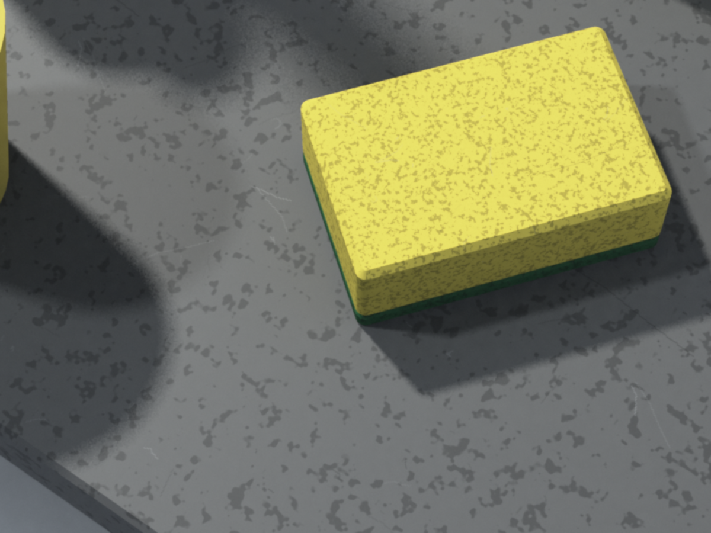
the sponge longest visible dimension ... 101 millimeters
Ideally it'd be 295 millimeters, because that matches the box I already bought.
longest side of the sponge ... 101 millimeters
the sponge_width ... 70 millimeters
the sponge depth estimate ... 591 millimeters
